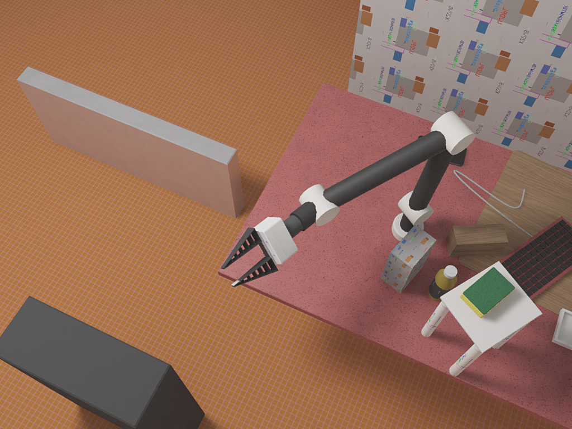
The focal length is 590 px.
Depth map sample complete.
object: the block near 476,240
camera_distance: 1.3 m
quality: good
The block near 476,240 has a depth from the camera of 1.3 m.
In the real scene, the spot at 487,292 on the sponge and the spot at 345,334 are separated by 0.82 m, point to point.
